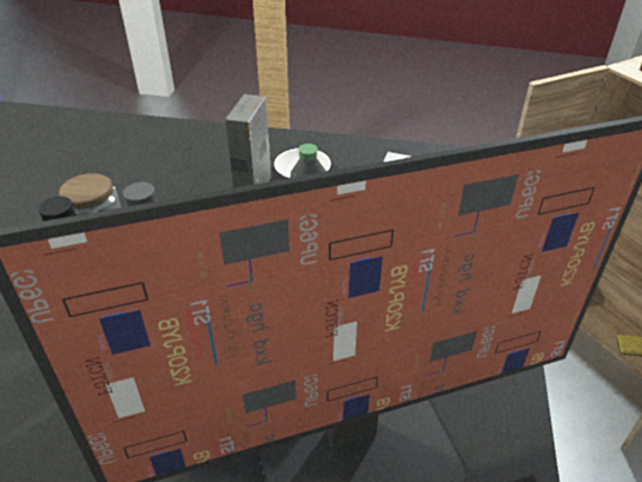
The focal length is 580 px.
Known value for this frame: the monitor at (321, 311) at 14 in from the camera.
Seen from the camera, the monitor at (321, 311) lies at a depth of 14 in.
